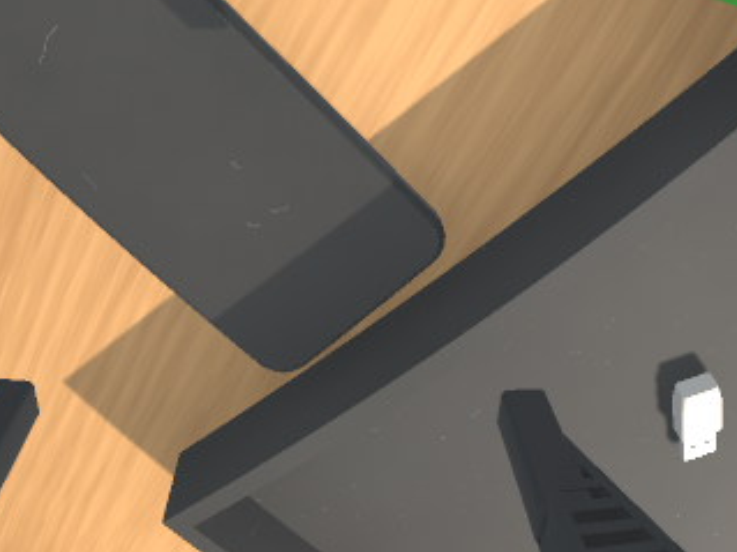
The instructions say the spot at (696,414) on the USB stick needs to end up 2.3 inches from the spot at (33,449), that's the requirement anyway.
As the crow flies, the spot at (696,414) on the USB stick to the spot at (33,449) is 9 inches.
